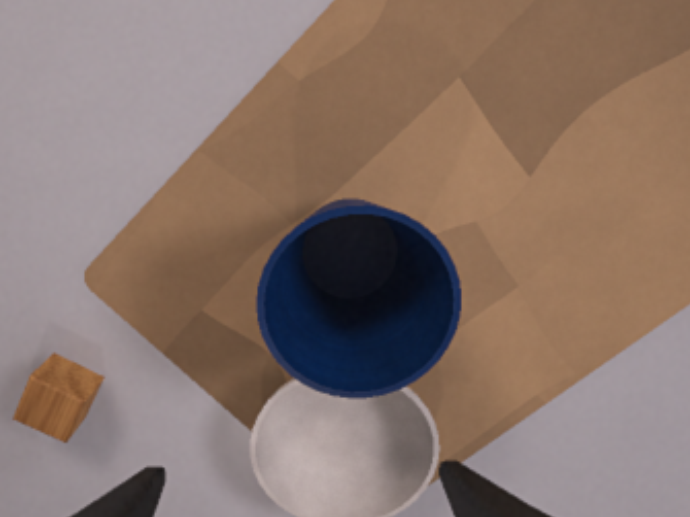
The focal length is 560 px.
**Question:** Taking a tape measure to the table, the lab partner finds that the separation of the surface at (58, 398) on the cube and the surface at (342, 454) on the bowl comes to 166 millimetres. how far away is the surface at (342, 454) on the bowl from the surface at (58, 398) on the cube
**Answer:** 166 millimetres.

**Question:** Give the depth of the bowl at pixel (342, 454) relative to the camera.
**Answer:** ~330 millimetres.

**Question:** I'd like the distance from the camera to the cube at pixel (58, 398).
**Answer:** ~286 millimetres.

